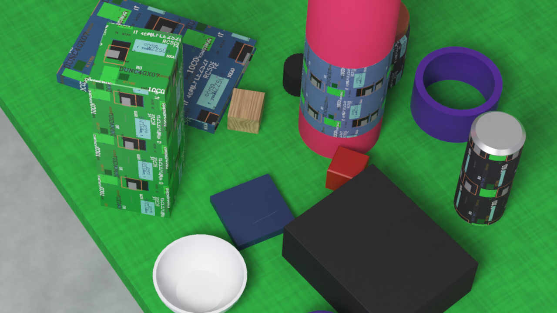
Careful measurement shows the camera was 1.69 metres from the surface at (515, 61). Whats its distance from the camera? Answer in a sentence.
The surface at (515, 61) sits 1.69 metres from the camera.
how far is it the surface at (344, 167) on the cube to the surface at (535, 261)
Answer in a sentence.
The Euclidean distance from the surface at (344, 167) on the cube to the surface at (535, 261) measures 0.21 metres.
